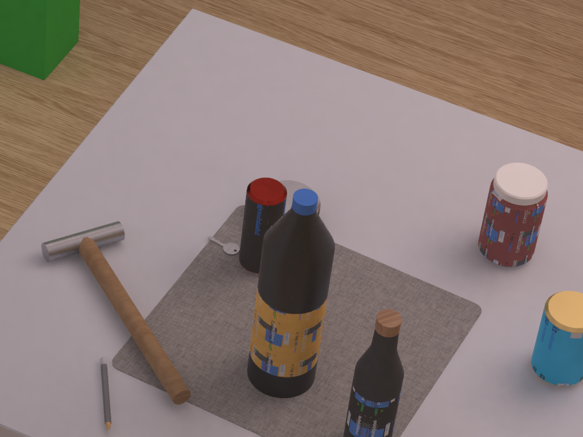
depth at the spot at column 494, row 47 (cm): 453
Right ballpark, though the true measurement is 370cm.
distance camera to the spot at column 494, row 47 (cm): 370
